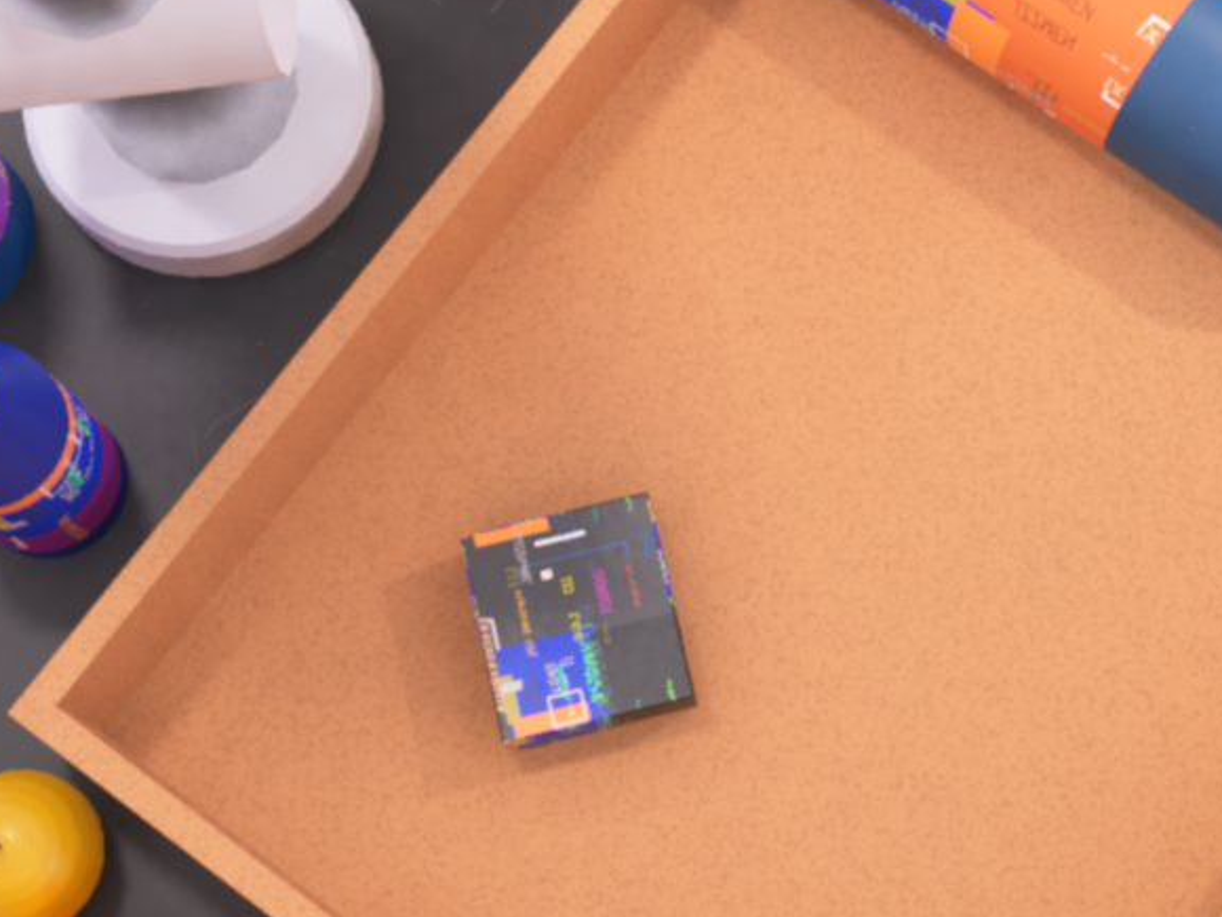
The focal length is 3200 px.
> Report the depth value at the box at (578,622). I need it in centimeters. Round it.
119
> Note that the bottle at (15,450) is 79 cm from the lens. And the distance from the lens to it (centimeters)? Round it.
79
